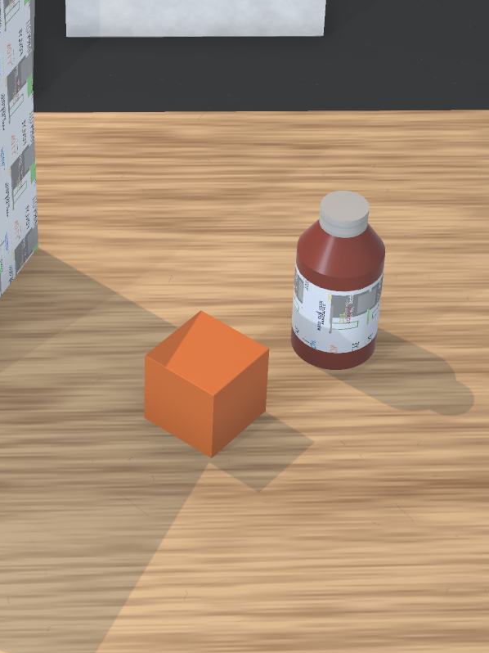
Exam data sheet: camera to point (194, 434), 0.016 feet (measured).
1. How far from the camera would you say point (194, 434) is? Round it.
I think there's been a mix-up: it looks like 4 feet, not 0.016 feet.
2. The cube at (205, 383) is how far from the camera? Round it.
About 4 feet
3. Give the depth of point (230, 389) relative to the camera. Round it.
About 4 feet
